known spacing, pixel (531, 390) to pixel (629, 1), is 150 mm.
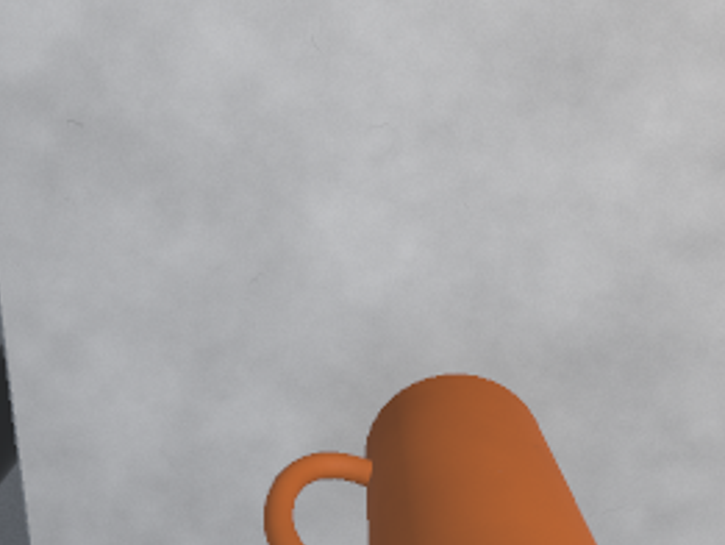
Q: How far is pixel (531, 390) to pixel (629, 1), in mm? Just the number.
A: 150
